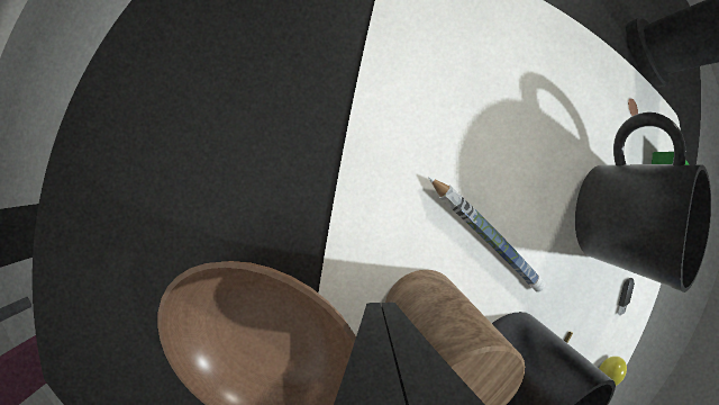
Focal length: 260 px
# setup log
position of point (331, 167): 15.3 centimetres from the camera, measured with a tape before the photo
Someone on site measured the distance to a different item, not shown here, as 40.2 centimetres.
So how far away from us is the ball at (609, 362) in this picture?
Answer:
about 16.4 centimetres
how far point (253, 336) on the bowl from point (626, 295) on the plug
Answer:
about 35.3 centimetres
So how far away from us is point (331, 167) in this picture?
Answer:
15.3 centimetres
